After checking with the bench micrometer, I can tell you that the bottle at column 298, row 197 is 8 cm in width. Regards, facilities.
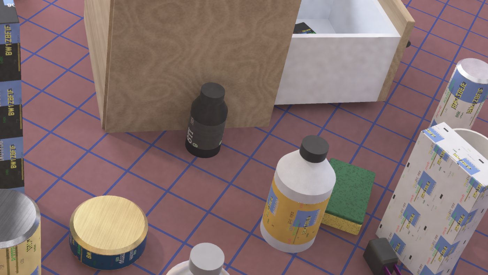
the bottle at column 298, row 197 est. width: 8 cm
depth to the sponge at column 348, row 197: 114.4 cm
